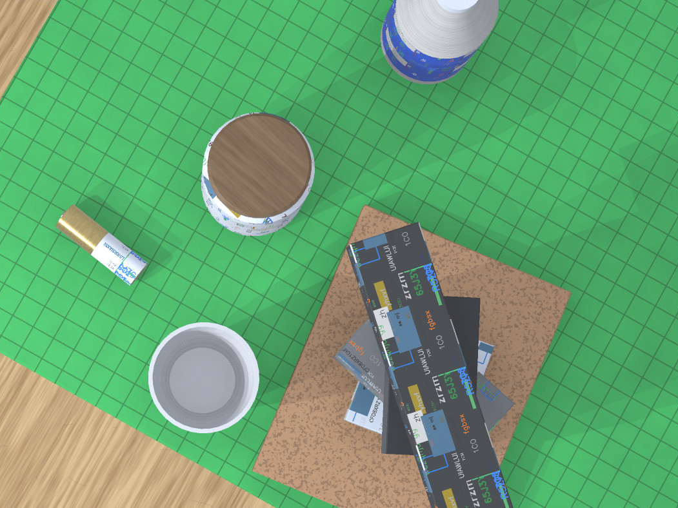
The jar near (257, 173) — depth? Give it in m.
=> 1.7 m.
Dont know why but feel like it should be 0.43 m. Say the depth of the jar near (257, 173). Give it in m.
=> It's about 1.7 m away.
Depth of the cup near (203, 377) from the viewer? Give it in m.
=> The camera is 1.82 m from the cup near (203, 377).
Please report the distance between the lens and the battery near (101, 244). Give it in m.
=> Close to 1.8 m.
